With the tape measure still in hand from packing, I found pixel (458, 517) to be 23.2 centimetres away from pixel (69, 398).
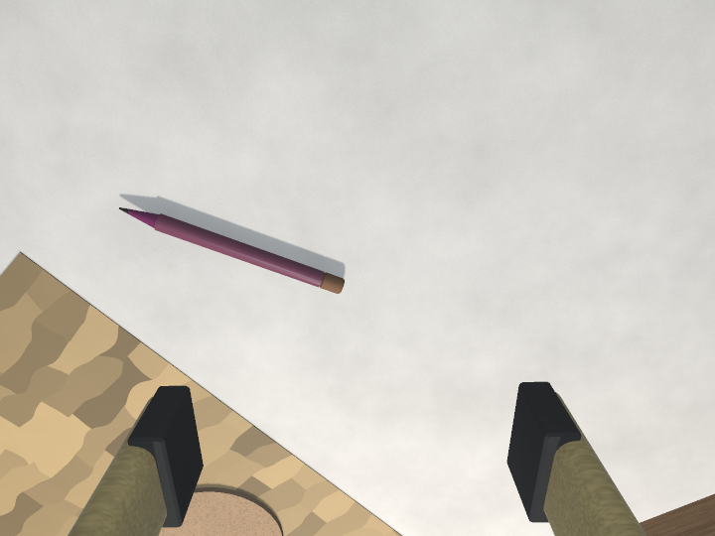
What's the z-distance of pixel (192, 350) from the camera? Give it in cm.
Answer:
approx. 24.1 centimetres
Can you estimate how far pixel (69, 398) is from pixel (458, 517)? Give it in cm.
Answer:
23.2 centimetres
